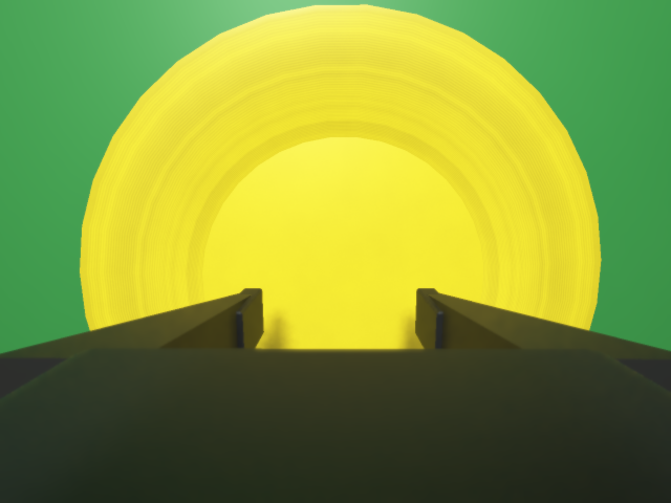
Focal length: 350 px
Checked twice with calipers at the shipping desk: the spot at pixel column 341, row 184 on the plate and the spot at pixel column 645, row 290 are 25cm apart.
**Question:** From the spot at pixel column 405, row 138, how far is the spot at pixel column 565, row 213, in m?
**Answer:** 0.122m

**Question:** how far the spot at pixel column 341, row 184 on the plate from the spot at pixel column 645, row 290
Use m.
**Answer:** 0.25m

